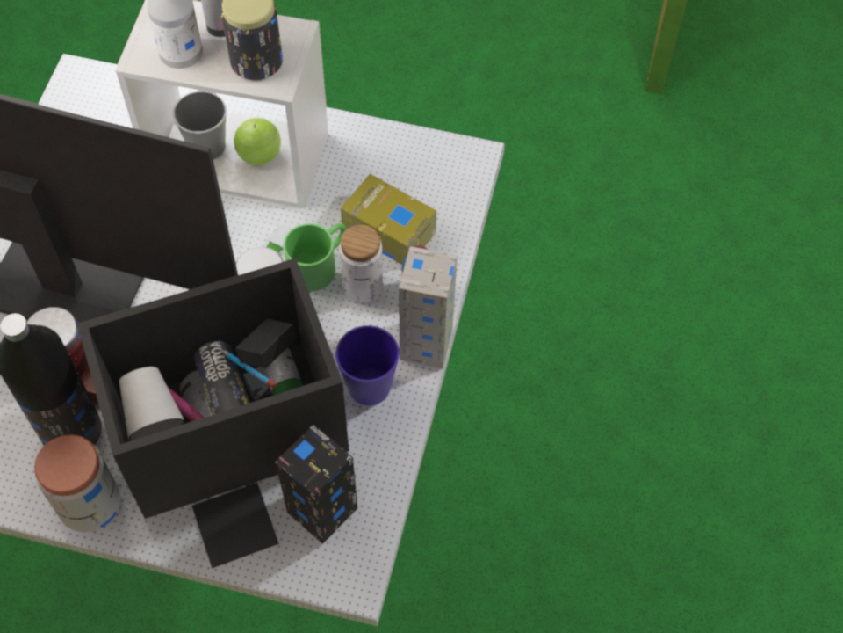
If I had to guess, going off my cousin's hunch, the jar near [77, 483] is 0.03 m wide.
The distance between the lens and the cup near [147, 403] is 1.67 m.
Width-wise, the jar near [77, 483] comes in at 0.08 m.
